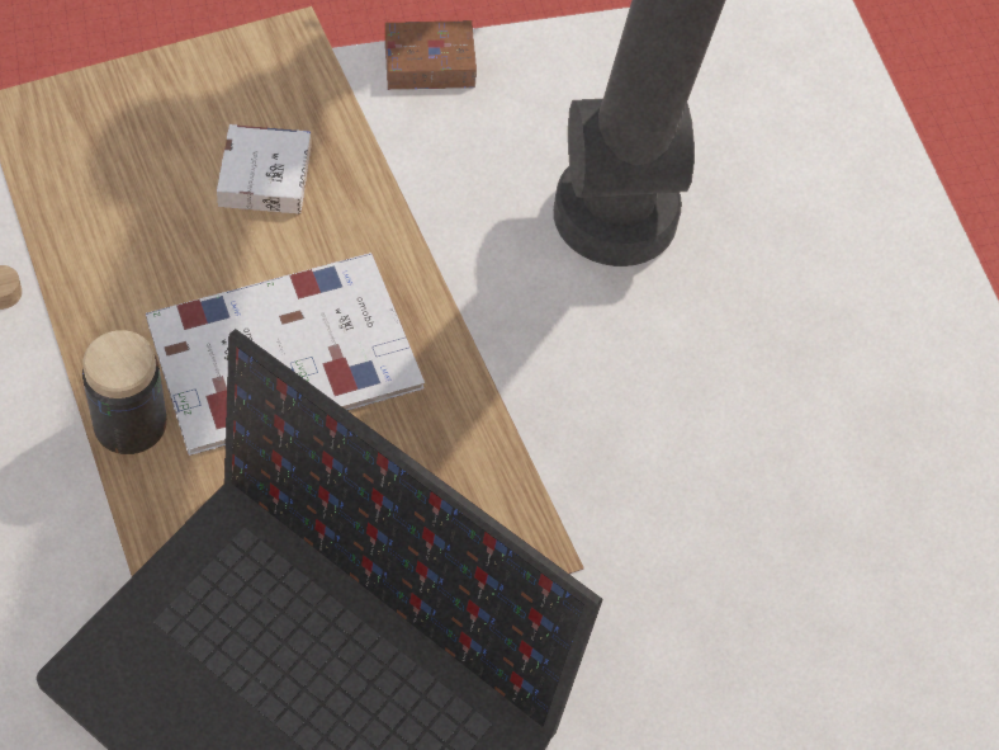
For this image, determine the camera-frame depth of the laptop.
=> 4.8 feet
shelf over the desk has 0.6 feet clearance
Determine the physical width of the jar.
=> 0.2 feet
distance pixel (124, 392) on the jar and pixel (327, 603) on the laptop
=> 0.8 feet
